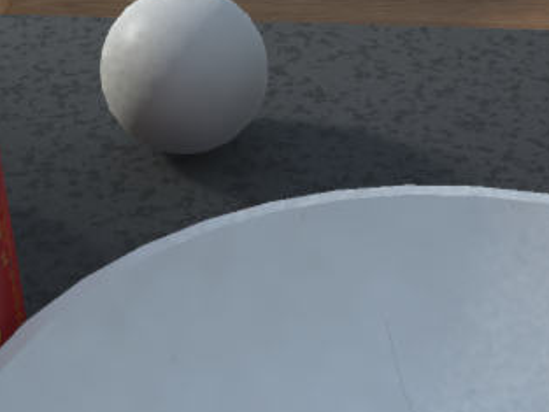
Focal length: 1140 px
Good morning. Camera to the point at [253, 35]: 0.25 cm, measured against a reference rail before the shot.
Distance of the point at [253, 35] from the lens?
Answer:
0.25 cm can't be right. It looks like about 0.248 meters.
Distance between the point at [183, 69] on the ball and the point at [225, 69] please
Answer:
0.009 meters
